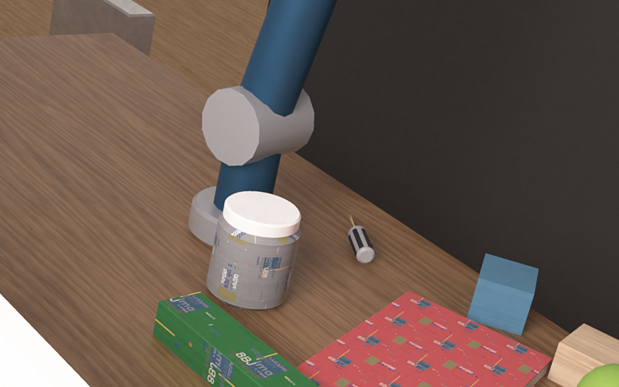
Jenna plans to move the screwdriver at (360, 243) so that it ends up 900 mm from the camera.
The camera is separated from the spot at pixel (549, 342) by 1289 mm.
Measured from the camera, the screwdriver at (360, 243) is 1366 mm away.
